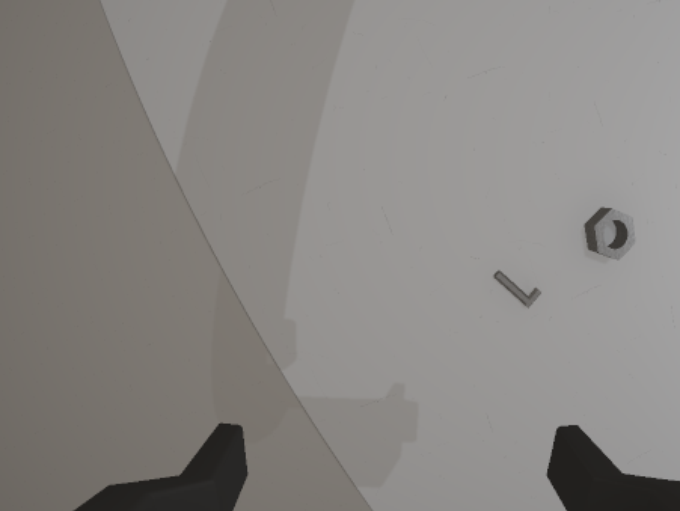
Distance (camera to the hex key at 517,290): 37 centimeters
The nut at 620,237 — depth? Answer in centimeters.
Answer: about 35.4 centimeters
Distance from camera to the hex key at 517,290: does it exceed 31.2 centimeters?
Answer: yes
